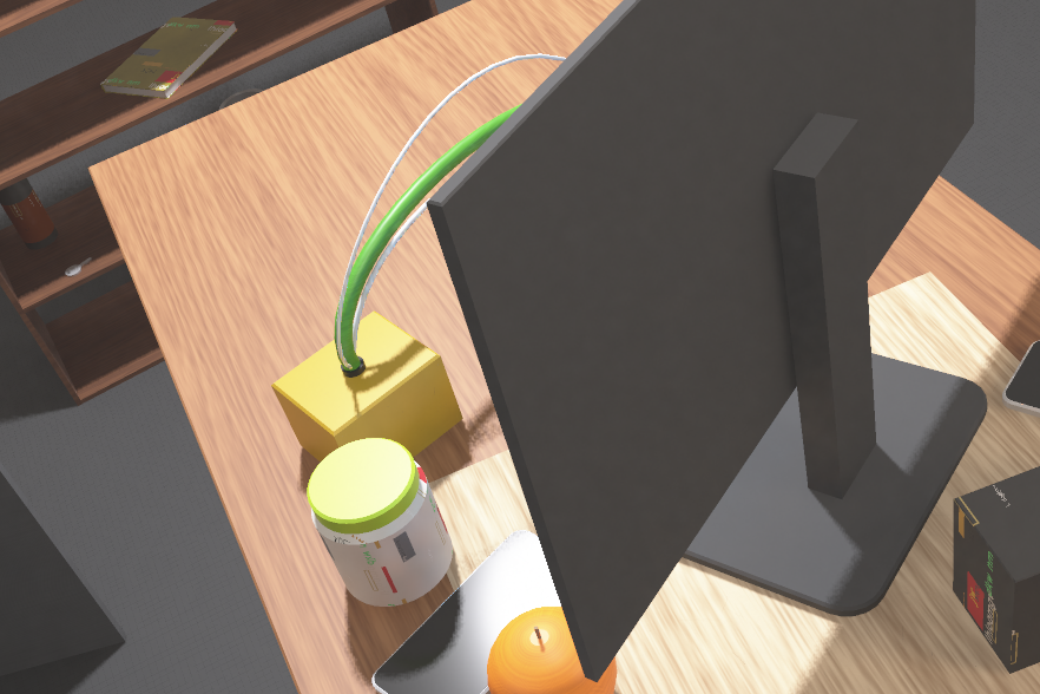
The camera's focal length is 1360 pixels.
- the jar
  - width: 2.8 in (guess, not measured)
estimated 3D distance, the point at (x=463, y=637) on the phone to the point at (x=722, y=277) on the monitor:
12.6 in.
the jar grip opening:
3.1 in.
